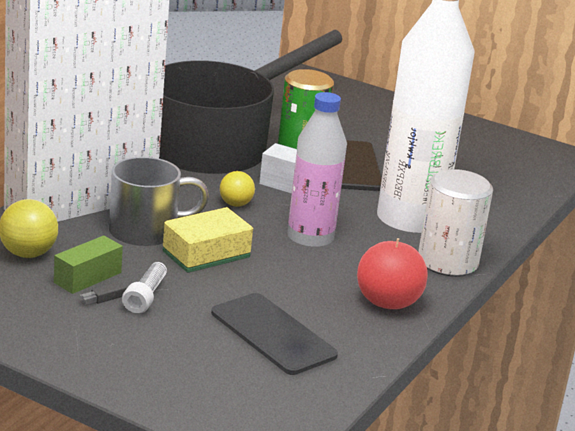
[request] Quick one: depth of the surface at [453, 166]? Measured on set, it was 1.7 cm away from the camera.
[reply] I think there's been a mix-up: it looks like 1.7 m, not 1.7 cm.
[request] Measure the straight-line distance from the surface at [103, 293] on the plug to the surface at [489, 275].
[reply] About 0.5 m
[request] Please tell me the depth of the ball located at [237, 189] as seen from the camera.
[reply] About 1.7 m
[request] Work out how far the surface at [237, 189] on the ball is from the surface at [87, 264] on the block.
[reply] About 0.3 m
